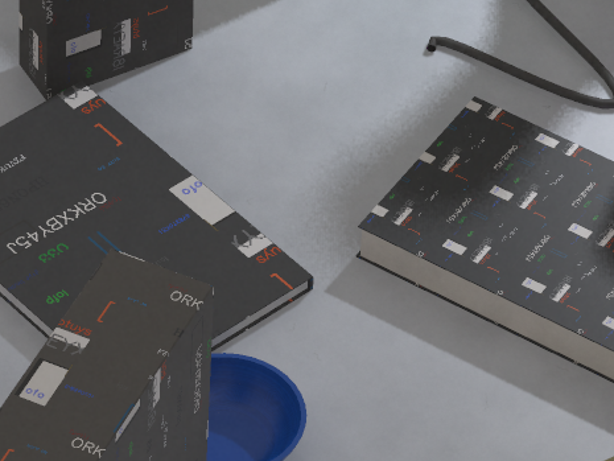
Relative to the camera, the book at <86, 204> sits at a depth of 249 cm.
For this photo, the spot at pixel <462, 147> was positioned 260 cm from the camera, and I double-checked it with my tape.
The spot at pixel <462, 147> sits 260 cm from the camera.
